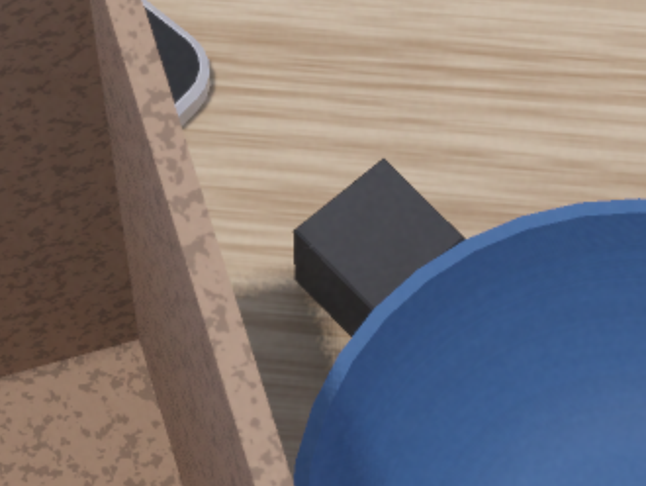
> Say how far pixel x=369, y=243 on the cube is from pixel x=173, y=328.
Approx. 10.3 cm
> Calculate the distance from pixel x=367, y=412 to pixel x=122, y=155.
Approx. 9.3 cm
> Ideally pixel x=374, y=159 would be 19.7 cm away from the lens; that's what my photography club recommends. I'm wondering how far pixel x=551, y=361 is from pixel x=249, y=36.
Approx. 10.3 cm
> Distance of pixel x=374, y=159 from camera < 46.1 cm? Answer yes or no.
No
